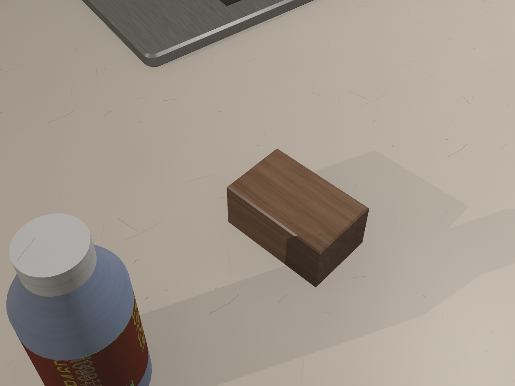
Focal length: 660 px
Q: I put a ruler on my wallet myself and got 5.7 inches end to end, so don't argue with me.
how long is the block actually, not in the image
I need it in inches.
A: 2.9 inches.
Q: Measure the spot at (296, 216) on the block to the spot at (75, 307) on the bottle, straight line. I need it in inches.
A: 5.5 inches.
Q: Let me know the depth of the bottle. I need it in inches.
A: 10 inches.
